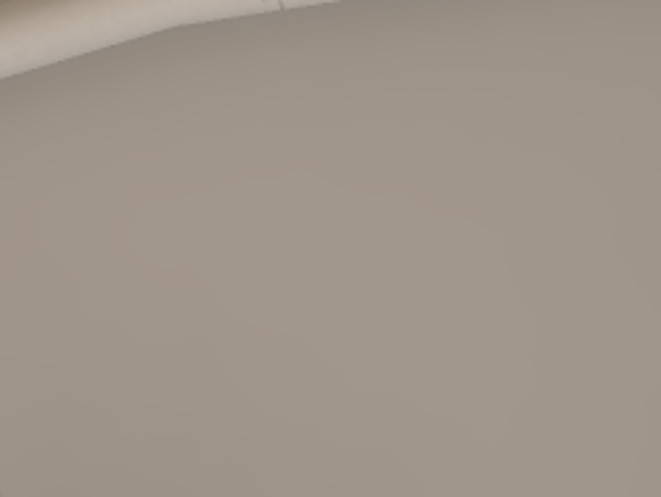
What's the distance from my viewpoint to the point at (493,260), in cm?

10.3 centimetres

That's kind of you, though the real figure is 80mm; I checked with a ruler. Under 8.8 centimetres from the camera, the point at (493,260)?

yes

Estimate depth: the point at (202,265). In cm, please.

7.6 centimetres

